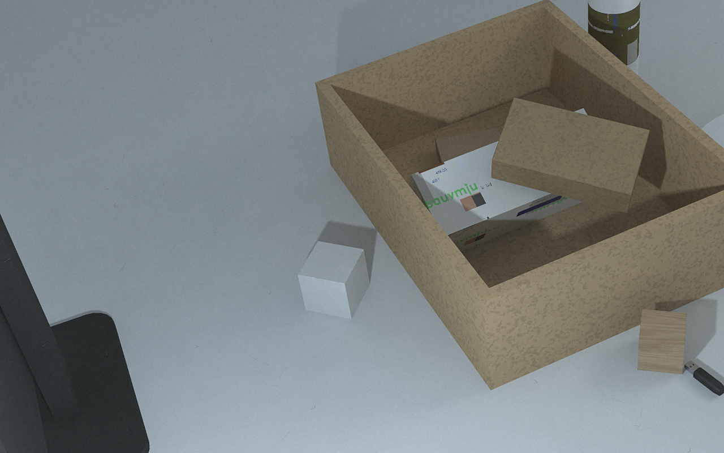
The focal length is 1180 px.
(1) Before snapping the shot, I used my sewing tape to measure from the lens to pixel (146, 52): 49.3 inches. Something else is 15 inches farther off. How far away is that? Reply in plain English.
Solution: Going by the figure you gave, it's 64.3 inches.
